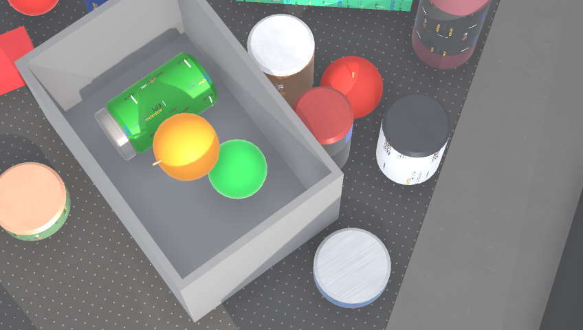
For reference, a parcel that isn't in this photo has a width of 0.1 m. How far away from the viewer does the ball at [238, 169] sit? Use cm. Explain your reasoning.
Real span ≈ 5.7 cm
Endpoints: (217, 160), (264, 180)
Span in pixels = sqrt((264 - 217)^2 + (180 - 160)^2) = 51 px
Focal length ≈ 1190 px
Distance = focal length * real span / span in pixels = 1190 * 5.7 / 51 = 133.0 cm
